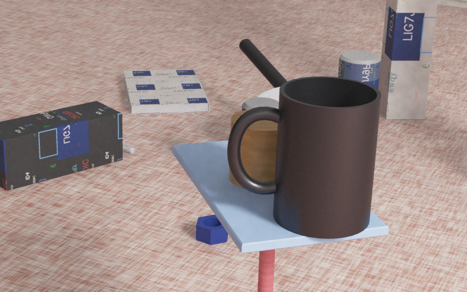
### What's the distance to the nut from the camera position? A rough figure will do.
1.16 metres.

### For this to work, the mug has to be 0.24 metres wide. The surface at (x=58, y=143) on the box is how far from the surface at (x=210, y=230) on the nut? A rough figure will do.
0.29 metres.

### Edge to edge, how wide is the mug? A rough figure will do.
0.11 metres.

